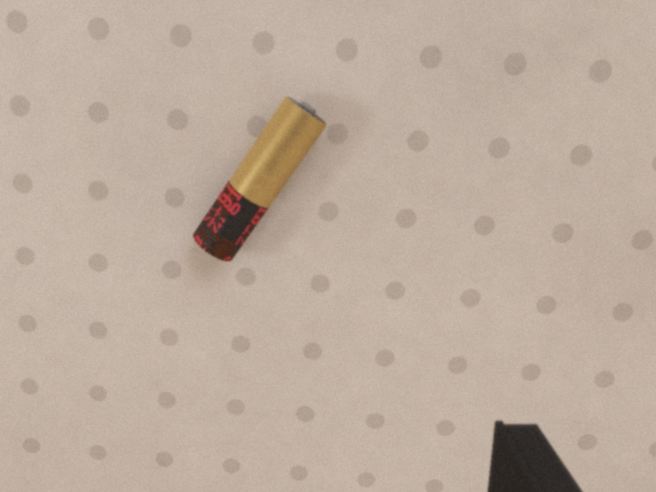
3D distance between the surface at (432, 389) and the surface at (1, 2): 17.9 centimetres
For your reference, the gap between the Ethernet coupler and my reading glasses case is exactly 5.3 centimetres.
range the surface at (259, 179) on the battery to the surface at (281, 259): 3.3 centimetres
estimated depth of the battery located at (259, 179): 18.1 centimetres
